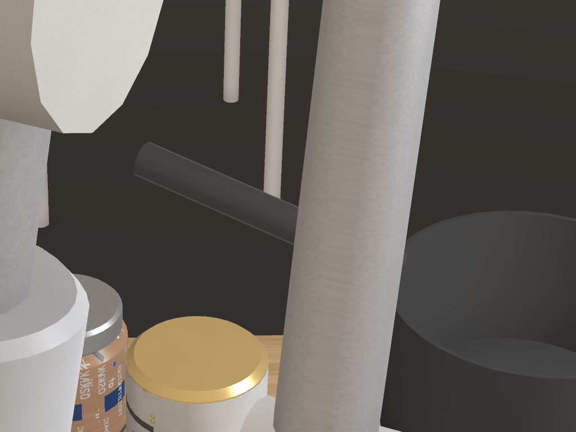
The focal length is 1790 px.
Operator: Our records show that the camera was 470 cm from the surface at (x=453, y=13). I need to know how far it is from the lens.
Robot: I'll go with the given 470 cm.
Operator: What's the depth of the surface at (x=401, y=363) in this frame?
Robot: It's 129.6 cm away.
